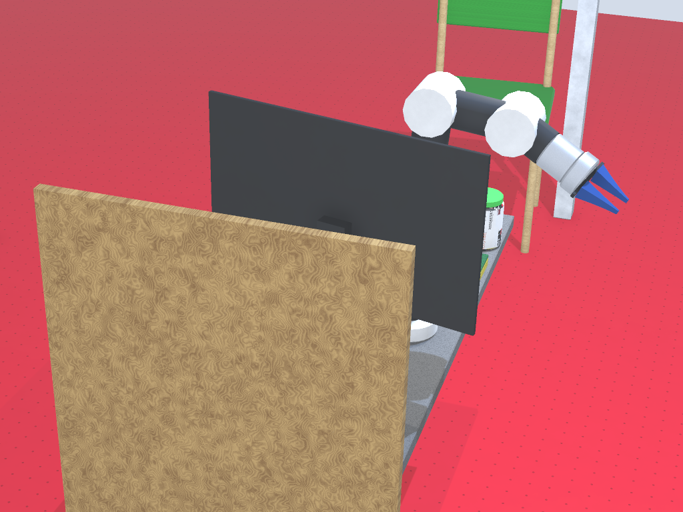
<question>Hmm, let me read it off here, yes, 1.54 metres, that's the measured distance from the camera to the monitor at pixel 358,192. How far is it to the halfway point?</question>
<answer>0.77 metres</answer>
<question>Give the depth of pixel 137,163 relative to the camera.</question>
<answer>About 3.5 metres</answer>
